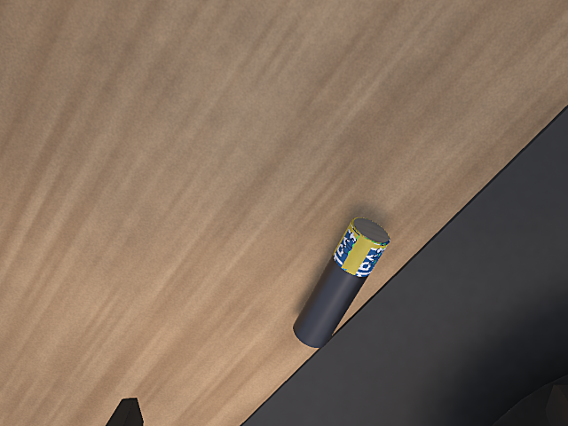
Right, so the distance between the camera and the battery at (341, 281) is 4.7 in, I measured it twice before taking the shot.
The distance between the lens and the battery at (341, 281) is 4.7 in.
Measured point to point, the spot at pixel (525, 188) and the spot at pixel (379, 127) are 1.5 in apart.
